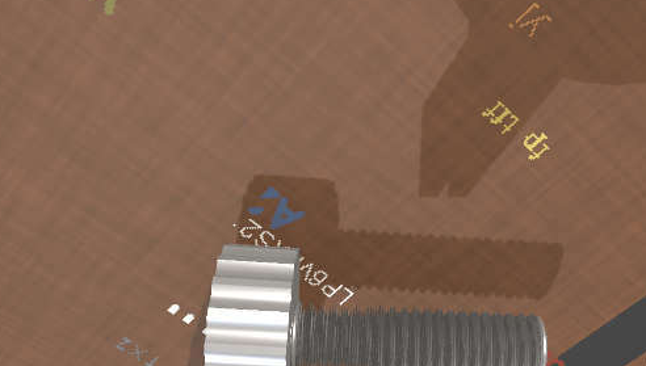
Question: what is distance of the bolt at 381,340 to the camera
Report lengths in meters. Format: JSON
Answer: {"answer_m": 0.15}

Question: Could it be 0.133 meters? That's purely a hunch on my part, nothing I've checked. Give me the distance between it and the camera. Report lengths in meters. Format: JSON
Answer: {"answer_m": 0.15}

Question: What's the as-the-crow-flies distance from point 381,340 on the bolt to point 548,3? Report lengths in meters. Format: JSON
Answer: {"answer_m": 0.075}

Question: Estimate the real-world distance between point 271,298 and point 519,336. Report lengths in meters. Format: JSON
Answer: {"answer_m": 0.053}

